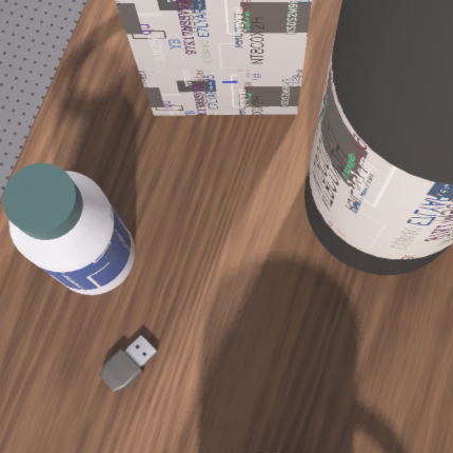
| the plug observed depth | 14.8 inches. |
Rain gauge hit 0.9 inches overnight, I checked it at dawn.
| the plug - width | 0.7 inches. |
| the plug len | 1.2 inches. |
